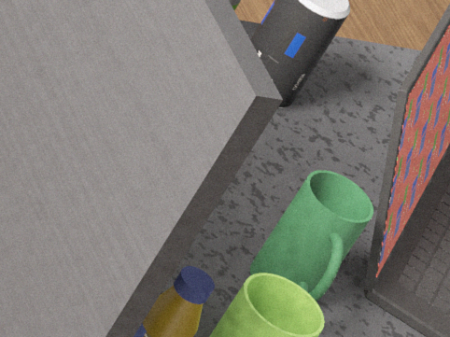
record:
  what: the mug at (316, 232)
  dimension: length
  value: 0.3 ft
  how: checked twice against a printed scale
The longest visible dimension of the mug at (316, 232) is 0.3 ft.
